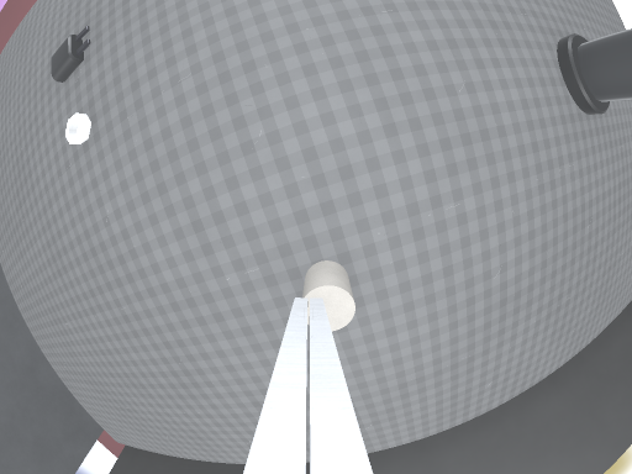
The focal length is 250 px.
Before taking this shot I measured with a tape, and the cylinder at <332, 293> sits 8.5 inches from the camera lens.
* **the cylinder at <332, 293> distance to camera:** 8.5 inches
